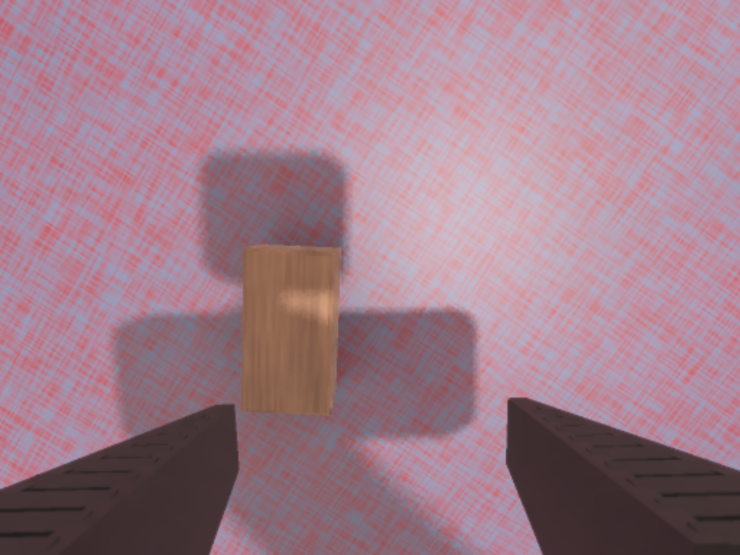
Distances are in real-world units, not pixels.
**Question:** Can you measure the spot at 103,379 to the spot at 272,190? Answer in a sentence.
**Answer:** I'd say 9.9 centimetres.

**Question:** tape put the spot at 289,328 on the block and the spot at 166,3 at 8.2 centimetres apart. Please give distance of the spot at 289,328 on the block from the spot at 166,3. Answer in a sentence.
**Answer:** You said it's 8.2 centimetres.

